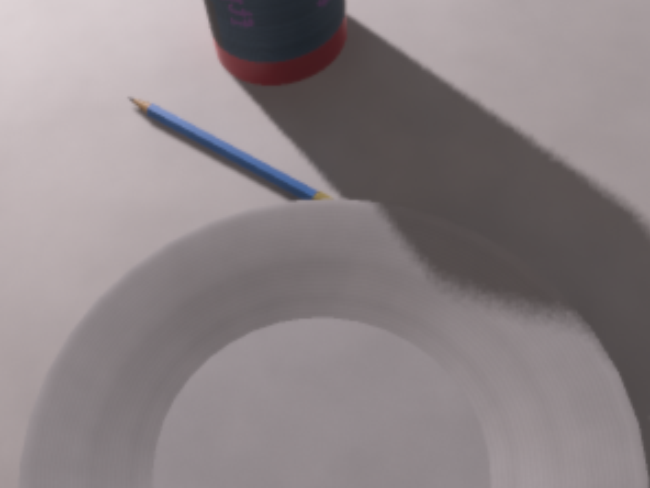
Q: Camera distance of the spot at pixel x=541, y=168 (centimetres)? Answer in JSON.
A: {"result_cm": 37.4}
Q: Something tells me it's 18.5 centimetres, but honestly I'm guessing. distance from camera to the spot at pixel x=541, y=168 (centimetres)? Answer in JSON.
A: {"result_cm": 37.4}
